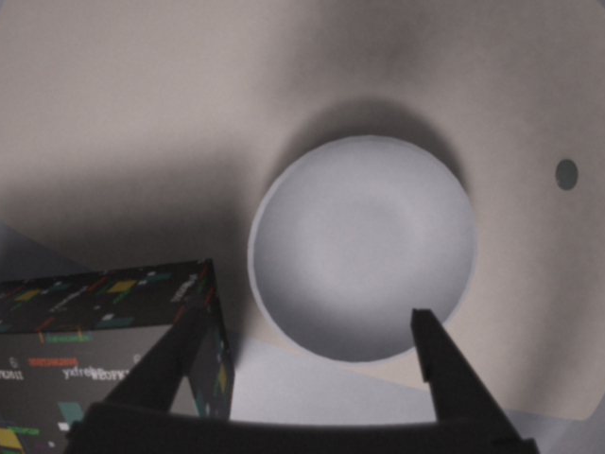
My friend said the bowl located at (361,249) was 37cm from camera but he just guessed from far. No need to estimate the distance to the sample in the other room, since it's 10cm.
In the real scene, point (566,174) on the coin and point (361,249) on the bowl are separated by 17cm, point to point.
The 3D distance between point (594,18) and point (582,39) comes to 3cm.
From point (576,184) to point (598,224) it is 5cm.
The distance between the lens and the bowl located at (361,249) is 23cm.
